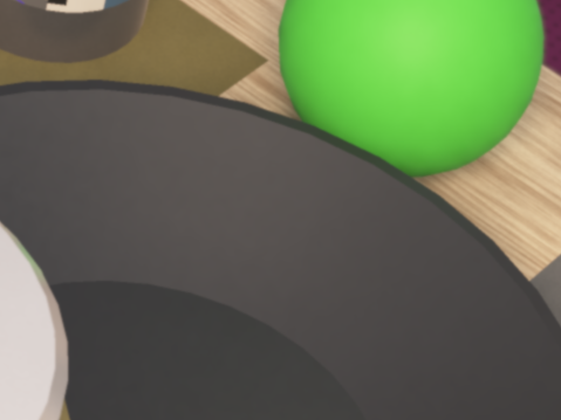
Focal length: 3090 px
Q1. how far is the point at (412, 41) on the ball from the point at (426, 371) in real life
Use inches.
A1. 2.7 inches

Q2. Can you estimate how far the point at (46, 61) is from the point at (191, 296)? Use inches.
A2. 3 inches

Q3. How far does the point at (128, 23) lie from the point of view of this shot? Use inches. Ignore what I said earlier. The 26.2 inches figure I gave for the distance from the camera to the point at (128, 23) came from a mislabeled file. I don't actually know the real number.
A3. 26.8 inches

